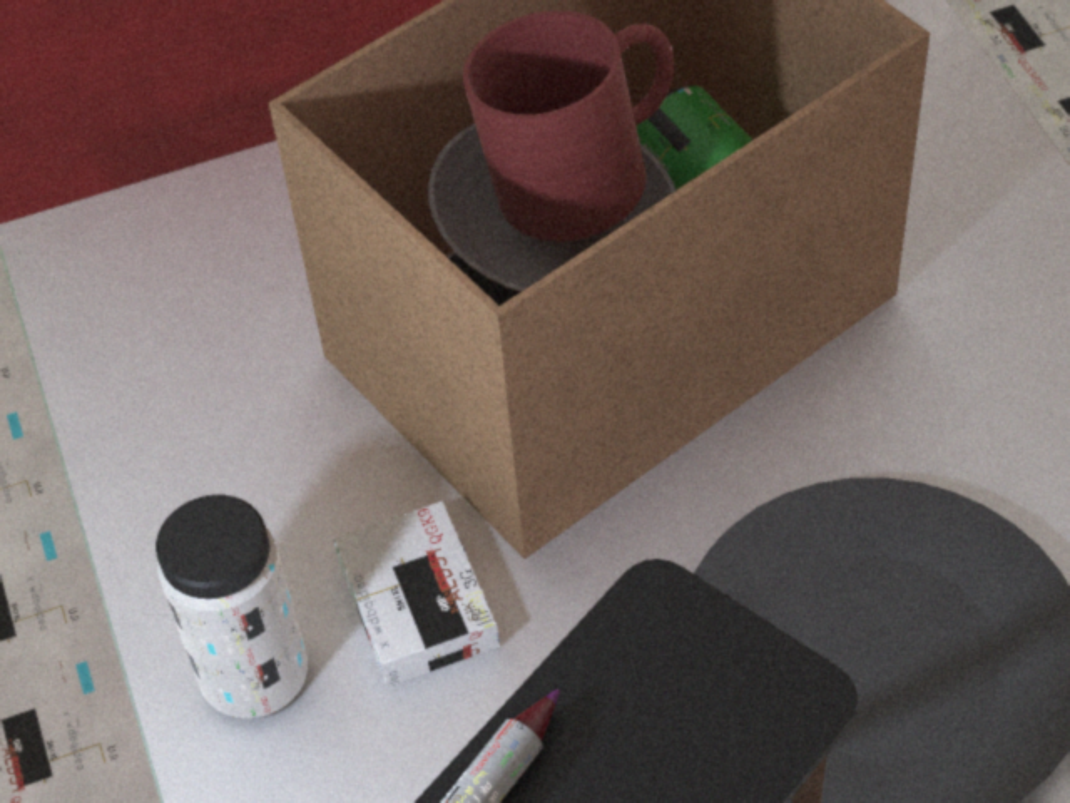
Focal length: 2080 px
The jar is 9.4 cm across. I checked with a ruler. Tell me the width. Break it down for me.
Physical size: about 9.4 cm (given)
So the width is 9.4 cm.
